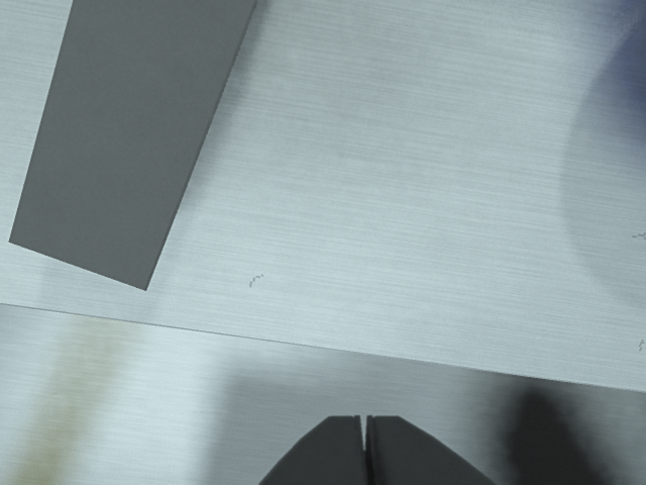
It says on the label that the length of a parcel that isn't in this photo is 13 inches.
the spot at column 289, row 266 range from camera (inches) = 8
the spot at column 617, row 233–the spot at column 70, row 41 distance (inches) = 6
